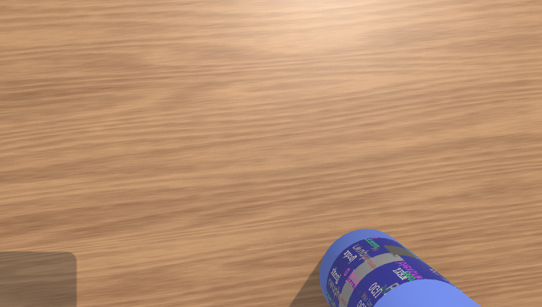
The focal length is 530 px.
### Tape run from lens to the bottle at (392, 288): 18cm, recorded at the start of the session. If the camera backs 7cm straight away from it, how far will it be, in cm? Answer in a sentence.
That would be 25cm.

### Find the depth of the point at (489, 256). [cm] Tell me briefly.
26cm from the camera.

